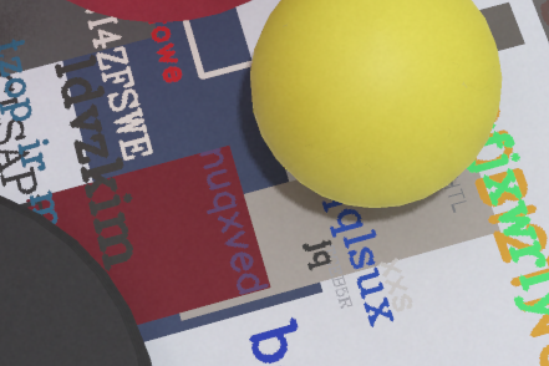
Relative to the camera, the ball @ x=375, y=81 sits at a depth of 0.37 meters.
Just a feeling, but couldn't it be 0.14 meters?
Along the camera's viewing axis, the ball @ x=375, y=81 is 0.37 meters out.
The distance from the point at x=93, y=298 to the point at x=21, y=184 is 0.05 meters.
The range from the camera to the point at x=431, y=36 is 0.37 meters.
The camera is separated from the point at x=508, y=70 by 0.44 meters.
